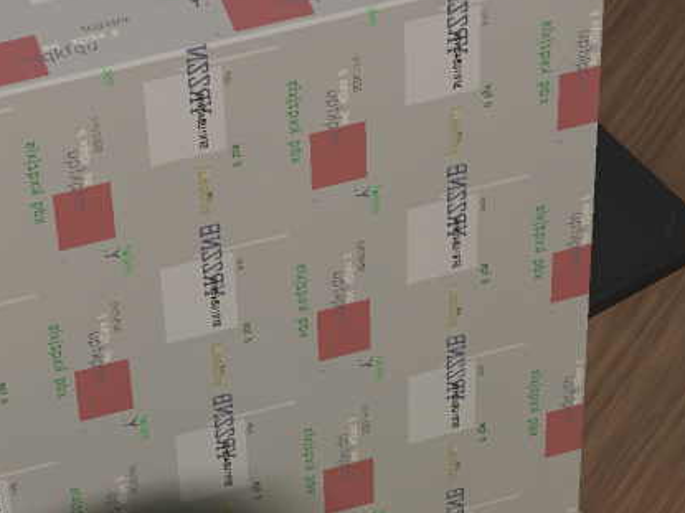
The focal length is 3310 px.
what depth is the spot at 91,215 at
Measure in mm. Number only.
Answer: 645
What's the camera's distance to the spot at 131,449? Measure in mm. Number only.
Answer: 699
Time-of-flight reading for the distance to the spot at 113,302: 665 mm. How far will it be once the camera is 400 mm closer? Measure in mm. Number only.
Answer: 265
